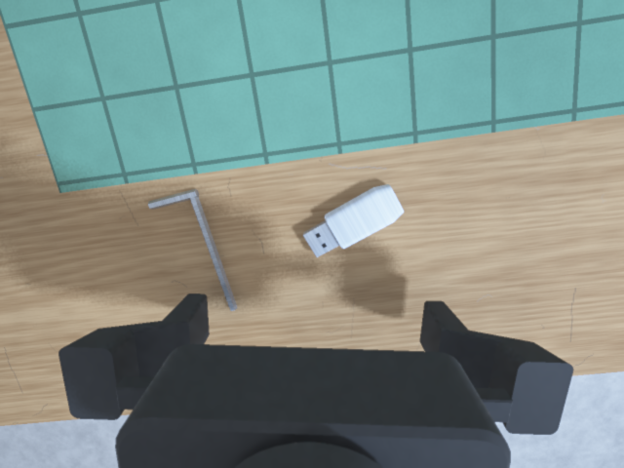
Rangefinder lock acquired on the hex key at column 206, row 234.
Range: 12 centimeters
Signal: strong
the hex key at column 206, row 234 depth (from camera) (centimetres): 12
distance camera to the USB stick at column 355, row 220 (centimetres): 11.3
